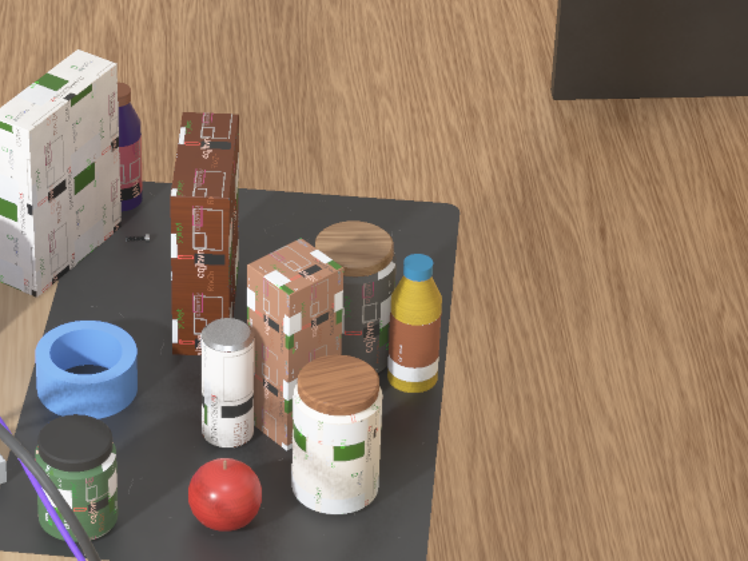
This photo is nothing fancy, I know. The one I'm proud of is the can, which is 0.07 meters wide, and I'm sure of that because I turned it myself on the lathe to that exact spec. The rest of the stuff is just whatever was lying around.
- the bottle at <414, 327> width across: 0.07 meters.
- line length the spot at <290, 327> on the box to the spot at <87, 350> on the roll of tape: 0.4 meters.
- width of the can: 0.07 meters.
